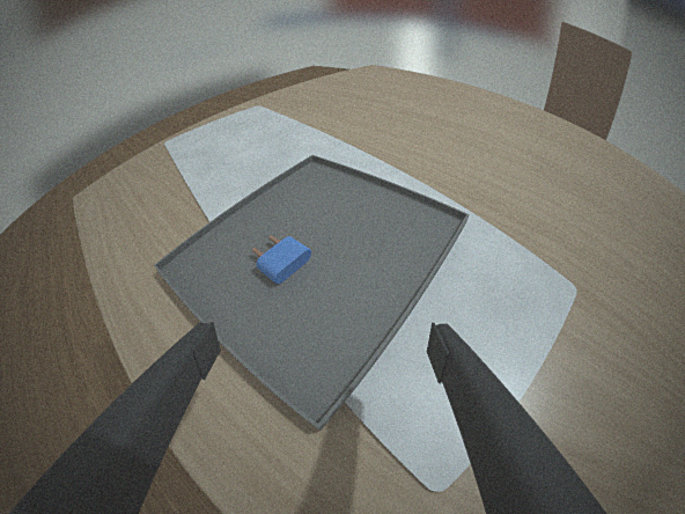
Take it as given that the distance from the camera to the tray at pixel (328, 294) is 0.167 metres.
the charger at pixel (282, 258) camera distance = 0.172 metres.
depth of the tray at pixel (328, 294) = 0.167 metres.
